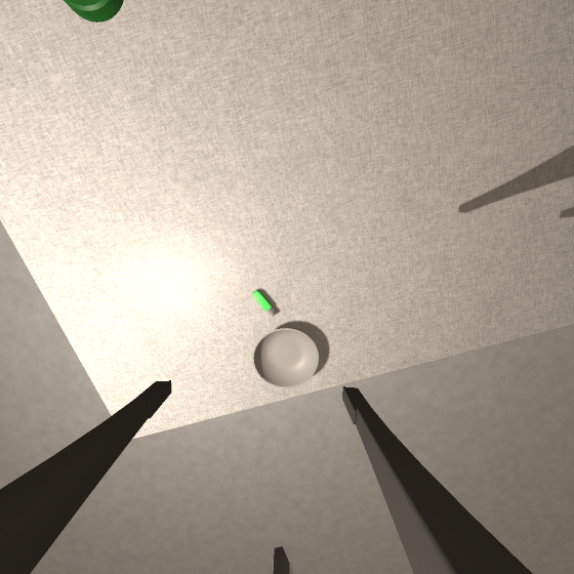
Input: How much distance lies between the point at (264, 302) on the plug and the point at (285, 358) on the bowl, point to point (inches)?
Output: 4.7 inches
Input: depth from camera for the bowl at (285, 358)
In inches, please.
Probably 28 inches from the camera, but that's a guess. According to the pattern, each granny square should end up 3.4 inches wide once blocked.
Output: 17.4 inches
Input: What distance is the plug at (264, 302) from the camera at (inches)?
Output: 16 inches
